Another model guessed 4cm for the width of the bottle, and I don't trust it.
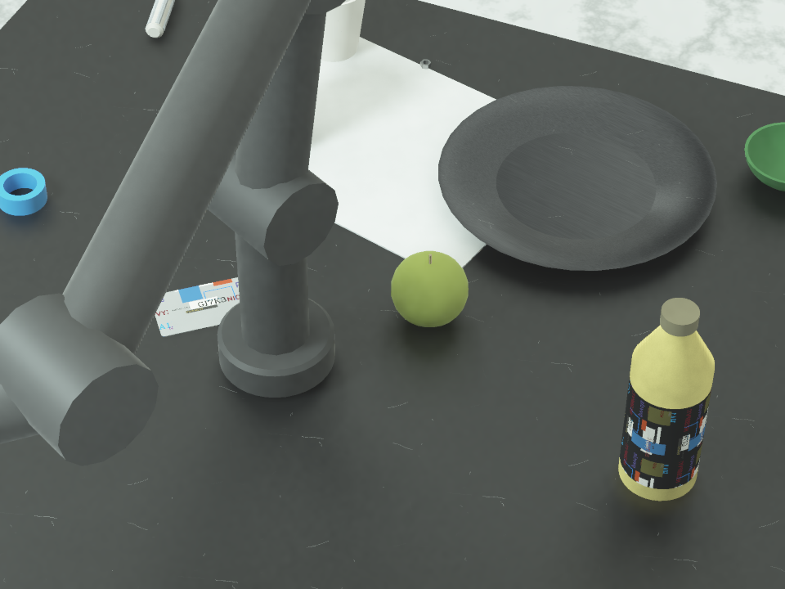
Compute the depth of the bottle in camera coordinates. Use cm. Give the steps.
Physical size ≈ 6.5 cm
Opposite edges: (627, 393), (708, 404)
Size in the image = sqrt((708 - 627)^2 + (404 - 393)^2) = 82 px
Focal length ≈ 2050 px
Depth = focal length * physical size / size in the image = 2050 * 6.5 / 82 = 162.5 cm
